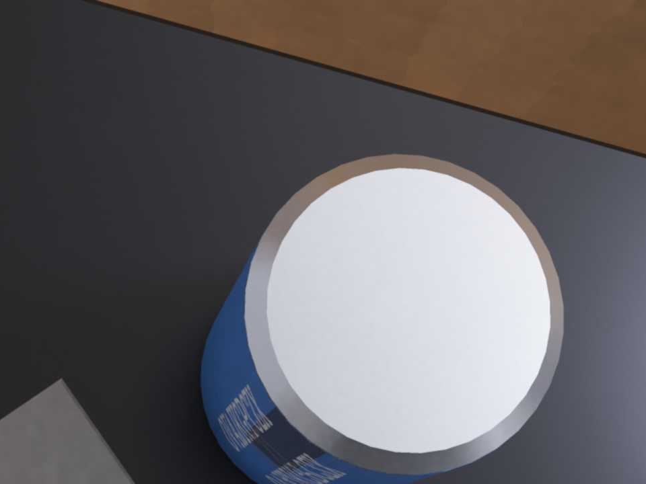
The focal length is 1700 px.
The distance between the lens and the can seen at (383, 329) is 13 inches.
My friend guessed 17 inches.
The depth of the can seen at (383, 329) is 13 inches.
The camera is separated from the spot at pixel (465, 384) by 13 inches.
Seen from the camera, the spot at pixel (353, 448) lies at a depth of 13 inches.
